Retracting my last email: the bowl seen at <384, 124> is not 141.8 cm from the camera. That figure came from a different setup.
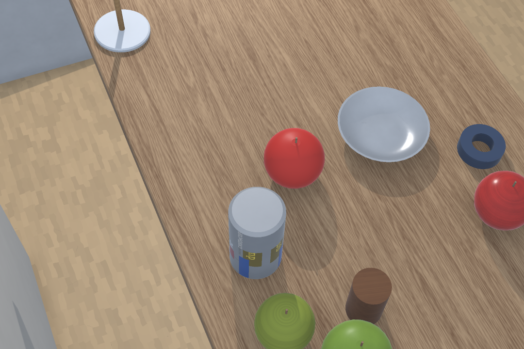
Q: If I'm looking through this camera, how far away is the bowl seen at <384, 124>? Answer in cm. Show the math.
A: True size ≈ 13.0 cm
Edges: (339, 113), (428, 135)
Size in pixels = √((428 − 339)² + (135 − 113)²) = 92 px
Focal length ≈ 750 px
Distance = focal length × true size / size in pixels = 750 × 13.0 / 92 = 106.0 cm
